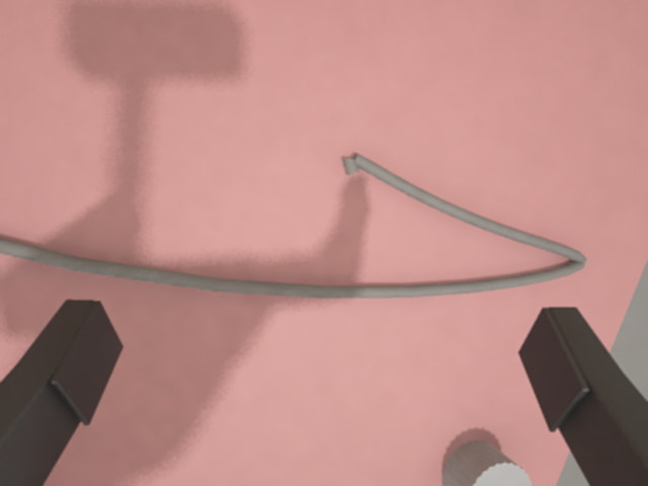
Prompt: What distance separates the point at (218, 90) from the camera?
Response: The depth is 205 millimeters.

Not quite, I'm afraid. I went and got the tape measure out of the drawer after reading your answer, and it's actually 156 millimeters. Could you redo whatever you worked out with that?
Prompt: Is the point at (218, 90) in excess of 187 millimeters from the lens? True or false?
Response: False

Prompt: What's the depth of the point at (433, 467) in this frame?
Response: It's 184 millimeters away.

